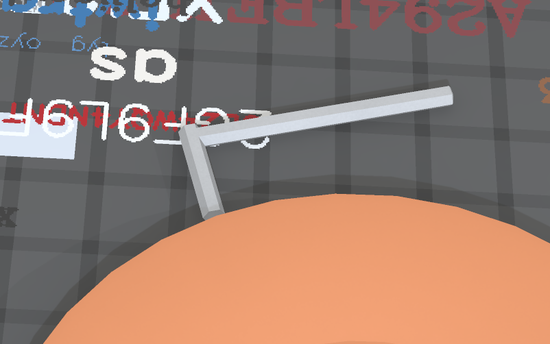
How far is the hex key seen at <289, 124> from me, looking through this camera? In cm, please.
~62 cm.
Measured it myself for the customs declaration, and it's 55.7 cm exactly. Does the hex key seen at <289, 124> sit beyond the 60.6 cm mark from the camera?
No.
